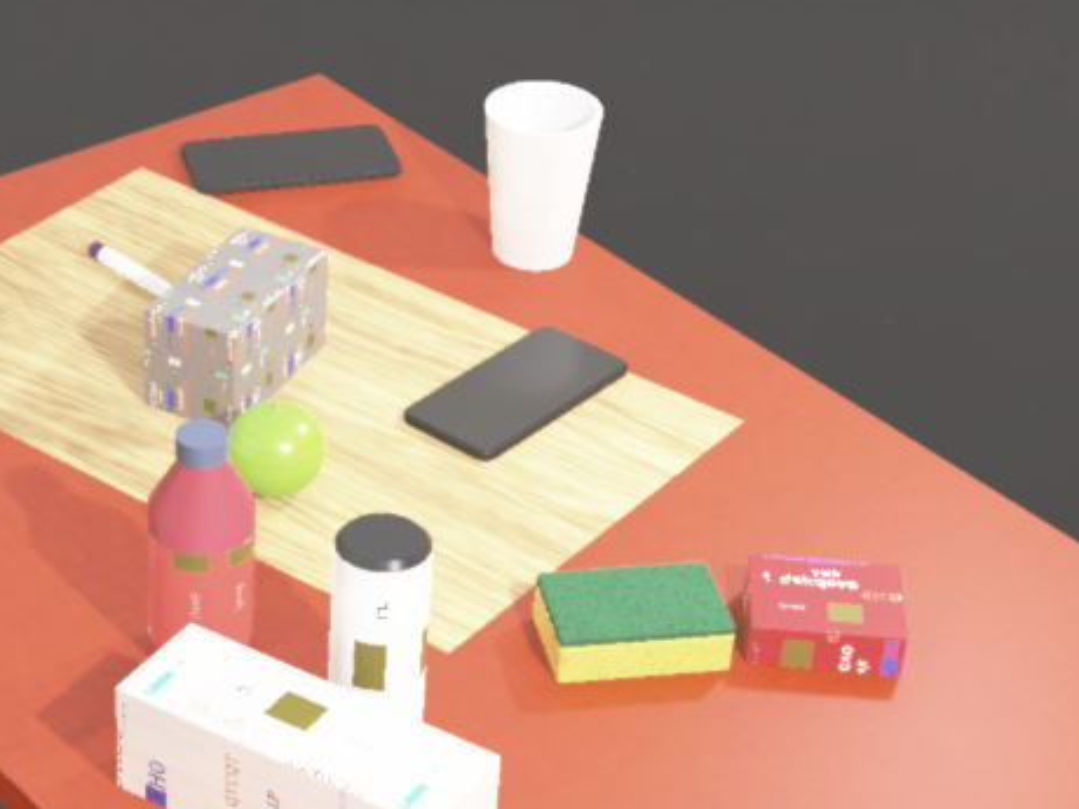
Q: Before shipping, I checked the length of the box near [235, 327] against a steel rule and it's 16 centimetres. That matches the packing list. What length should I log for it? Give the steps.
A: Physical size ≈ 16.0 cm (given)
So the length is 16.0 cm.
